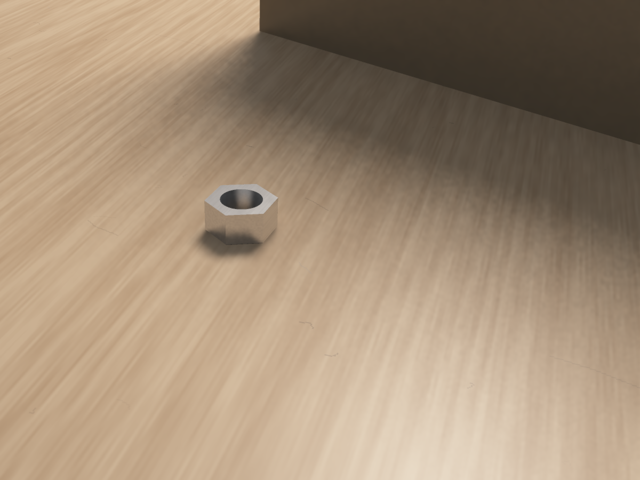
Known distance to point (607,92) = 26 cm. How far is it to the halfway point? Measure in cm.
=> 13 cm
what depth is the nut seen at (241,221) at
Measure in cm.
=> 19.4 cm
